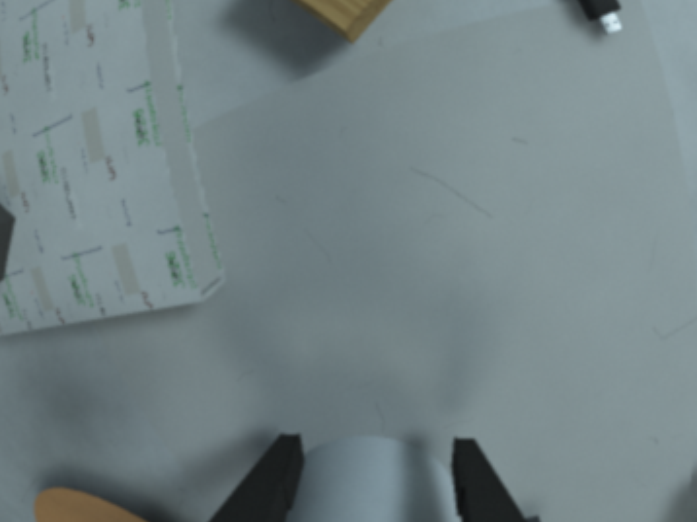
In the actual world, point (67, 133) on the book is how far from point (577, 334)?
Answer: approx 0.217m
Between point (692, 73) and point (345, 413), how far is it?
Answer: That's roughly 0.207m.
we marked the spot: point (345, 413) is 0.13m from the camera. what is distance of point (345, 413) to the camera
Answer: The answer is 0.13m.
